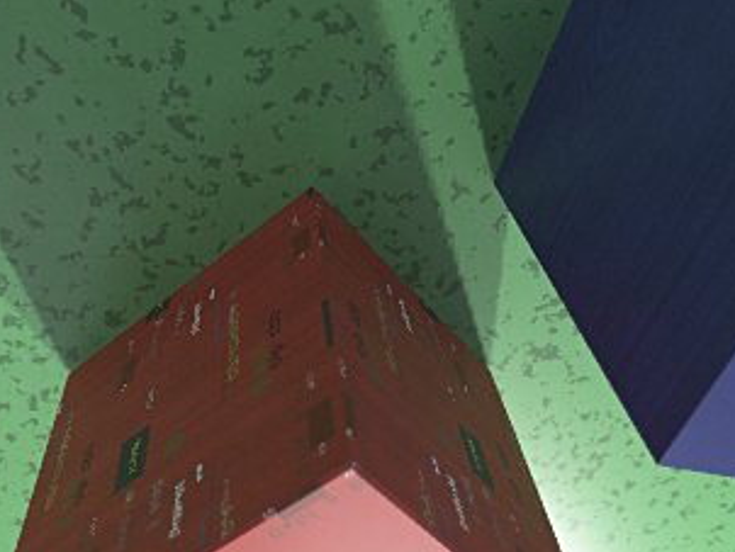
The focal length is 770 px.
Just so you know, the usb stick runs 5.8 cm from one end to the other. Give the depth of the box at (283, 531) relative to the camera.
I'd estimate 11.5 cm.
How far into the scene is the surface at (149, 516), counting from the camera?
The depth is 13.2 cm.
